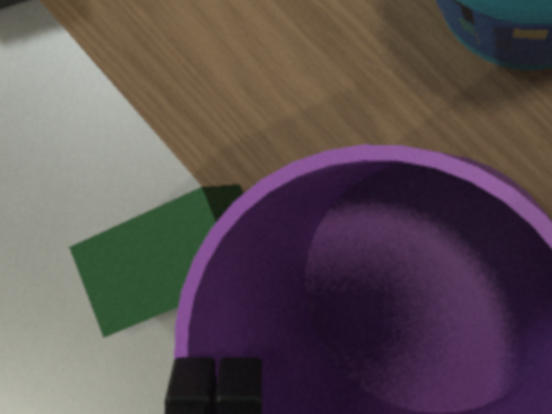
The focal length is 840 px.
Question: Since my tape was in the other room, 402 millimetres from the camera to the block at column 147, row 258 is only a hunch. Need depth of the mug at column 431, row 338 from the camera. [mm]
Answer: 274 millimetres

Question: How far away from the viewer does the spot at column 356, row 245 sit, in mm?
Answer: 279 millimetres

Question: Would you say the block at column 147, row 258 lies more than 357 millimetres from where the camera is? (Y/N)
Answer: N

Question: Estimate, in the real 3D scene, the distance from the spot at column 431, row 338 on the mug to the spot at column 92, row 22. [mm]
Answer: 163 millimetres

